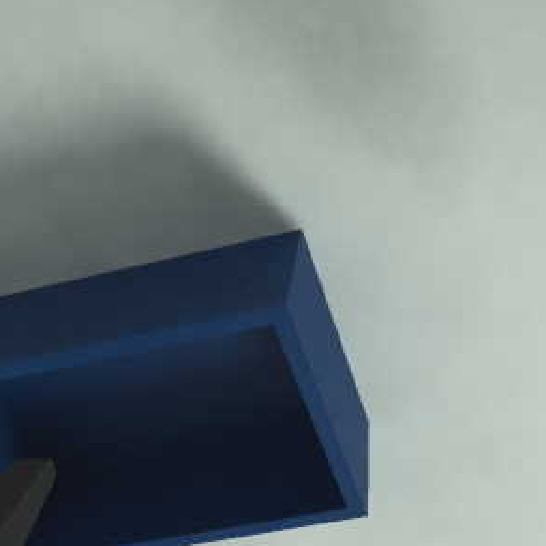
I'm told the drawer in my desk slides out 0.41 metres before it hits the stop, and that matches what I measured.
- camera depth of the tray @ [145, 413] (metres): 0.186
